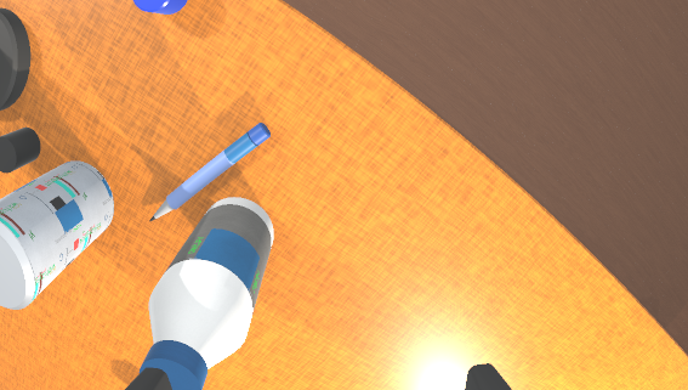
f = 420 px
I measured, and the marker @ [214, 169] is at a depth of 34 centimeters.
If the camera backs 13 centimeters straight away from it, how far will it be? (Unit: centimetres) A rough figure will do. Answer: That would be 47 centimeters.
